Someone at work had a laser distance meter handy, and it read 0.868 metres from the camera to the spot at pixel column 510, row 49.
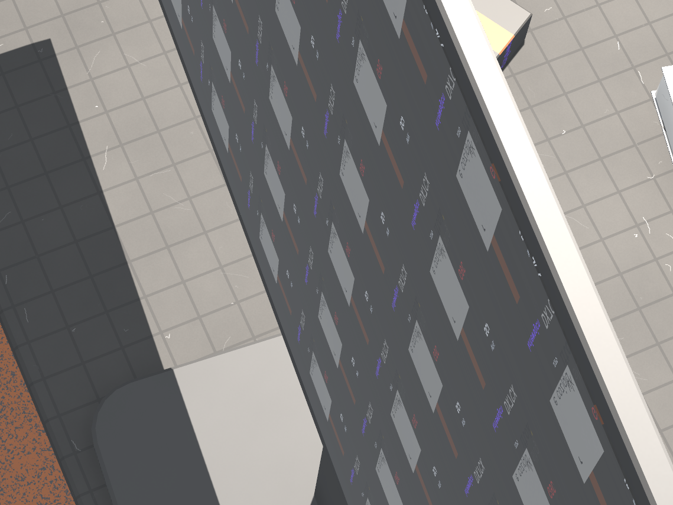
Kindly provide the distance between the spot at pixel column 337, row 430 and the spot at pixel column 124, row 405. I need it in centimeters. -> 17.9 centimeters.
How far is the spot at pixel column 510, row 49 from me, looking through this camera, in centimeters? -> 86.8 centimeters.
